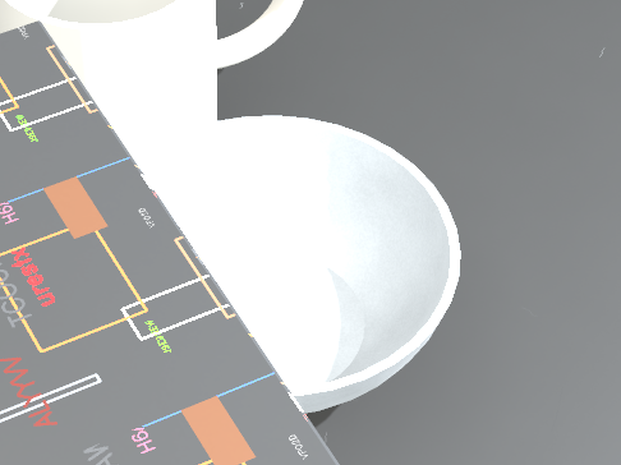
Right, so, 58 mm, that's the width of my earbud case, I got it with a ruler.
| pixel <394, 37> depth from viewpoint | 693 mm |
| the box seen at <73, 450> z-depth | 291 mm |
